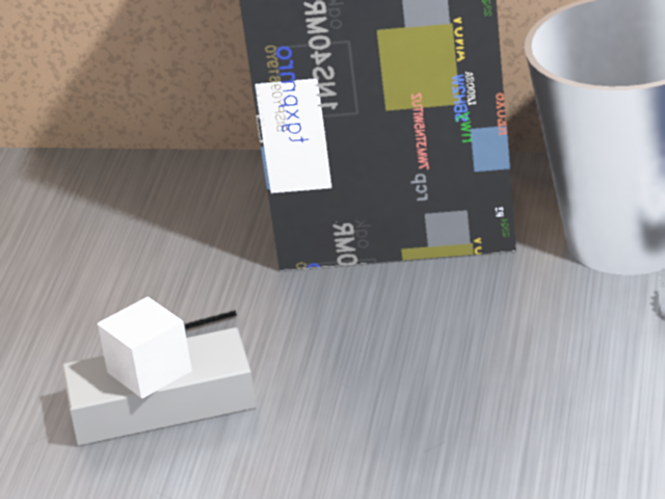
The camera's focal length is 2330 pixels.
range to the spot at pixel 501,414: 902 millimeters
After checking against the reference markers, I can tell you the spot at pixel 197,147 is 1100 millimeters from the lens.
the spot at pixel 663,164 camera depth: 941 millimeters
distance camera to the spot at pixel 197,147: 1100 millimeters
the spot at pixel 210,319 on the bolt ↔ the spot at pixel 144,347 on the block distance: 80 millimeters
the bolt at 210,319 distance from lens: 978 millimeters
